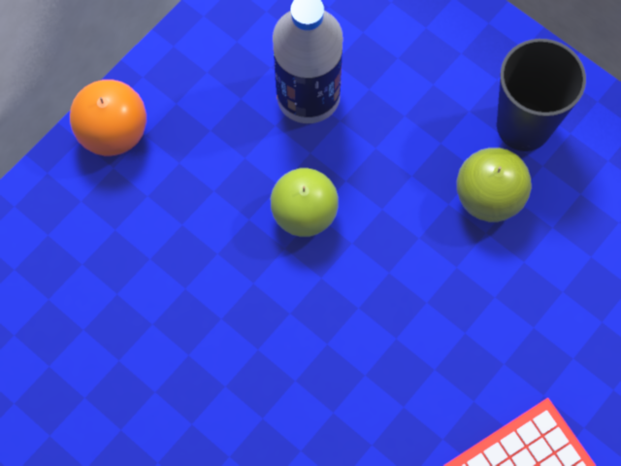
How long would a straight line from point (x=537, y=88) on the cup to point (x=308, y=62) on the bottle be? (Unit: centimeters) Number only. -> 25.5
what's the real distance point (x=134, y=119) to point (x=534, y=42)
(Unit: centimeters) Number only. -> 40.1
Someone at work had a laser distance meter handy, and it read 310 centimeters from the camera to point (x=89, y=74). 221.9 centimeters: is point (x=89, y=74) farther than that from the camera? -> Yes
